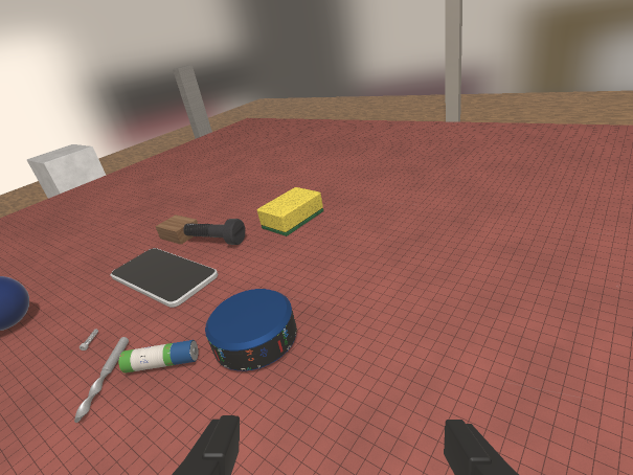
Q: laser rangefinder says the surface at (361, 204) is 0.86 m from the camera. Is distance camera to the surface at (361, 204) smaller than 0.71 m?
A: Nope.
